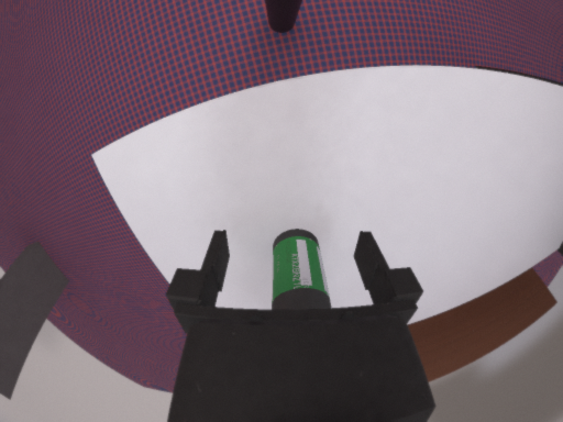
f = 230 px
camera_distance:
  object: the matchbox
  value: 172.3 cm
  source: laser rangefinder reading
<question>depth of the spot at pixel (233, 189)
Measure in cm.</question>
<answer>25.2 cm.</answer>
